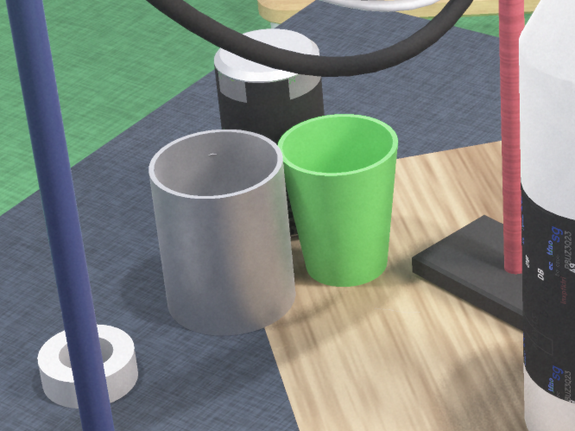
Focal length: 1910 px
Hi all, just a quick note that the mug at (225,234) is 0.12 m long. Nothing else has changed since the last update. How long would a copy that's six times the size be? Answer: 0.72 m
